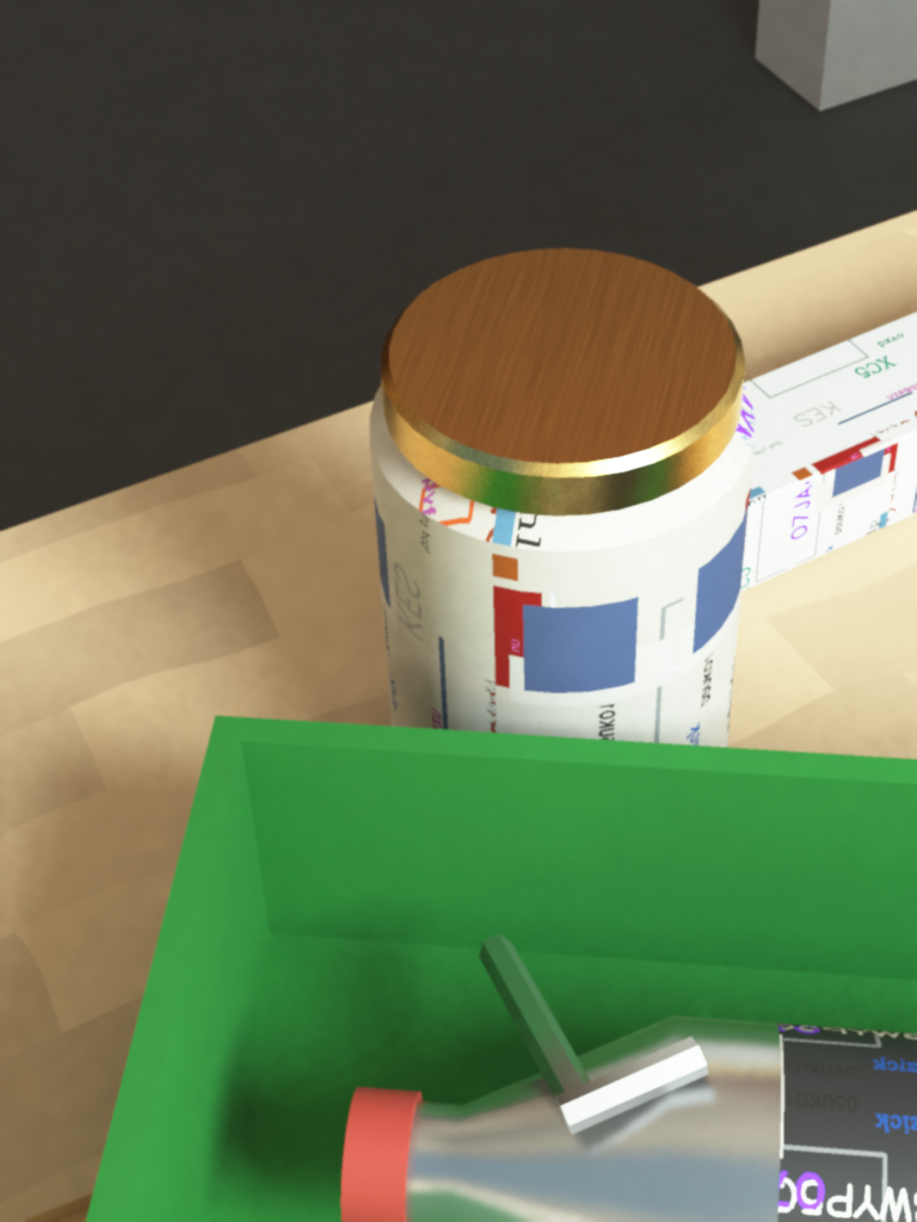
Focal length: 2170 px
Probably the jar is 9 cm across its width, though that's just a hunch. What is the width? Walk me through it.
Distance from the camera ≈ 49.2 cm
Endpoints: (373, 480), (747, 504)
Size in the image = sqrt((747 - 373)^2 + (504 - 480)^2) = 375 px
True size = distance from the camera * size in the image / focal length = 49.2 * 375 / 2170 = 8.5 cm
